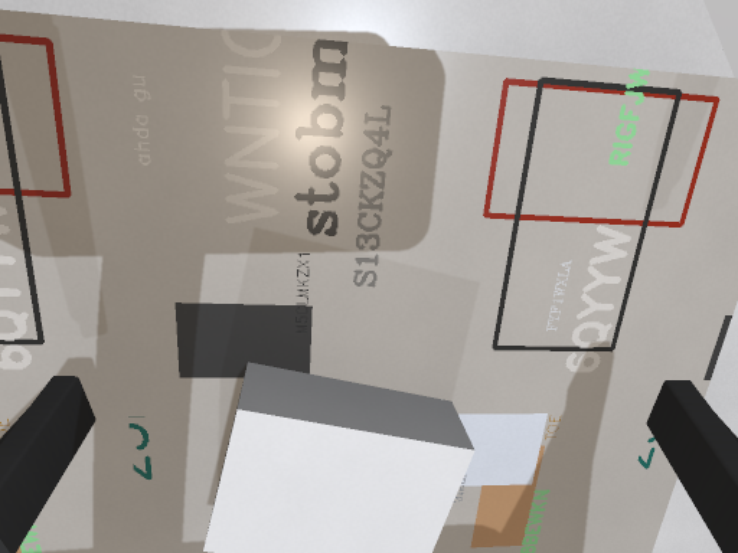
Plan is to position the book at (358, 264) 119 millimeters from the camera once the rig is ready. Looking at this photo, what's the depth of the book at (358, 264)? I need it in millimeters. 104 millimeters.
